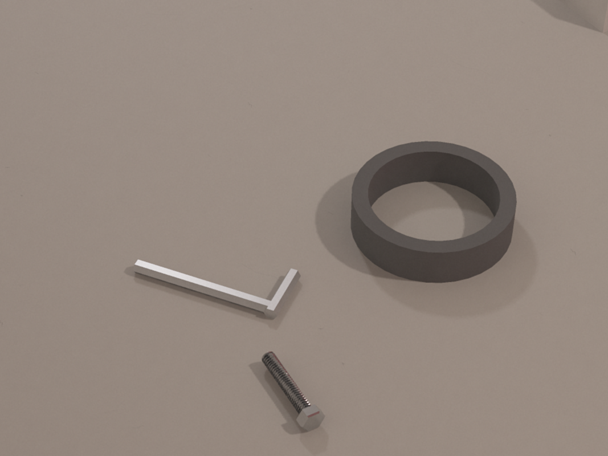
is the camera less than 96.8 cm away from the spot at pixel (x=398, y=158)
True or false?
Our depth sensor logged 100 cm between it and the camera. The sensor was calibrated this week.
false
